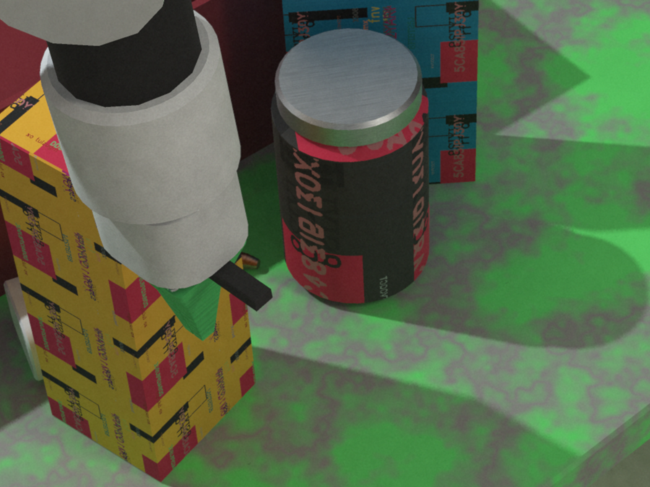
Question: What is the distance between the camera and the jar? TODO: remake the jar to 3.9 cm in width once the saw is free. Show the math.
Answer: True size ≈ 7.4 cm
Edge pixels: (276, 167), (428, 164)
Size in the image = sqrt((428 - 276)^2 + (167 - 164)^2) = 152 px
Focal length ≈ 1970 px
Distance = focal length * true size / size in the image = 1970 * 7.4 / 152 = 95.9 cm
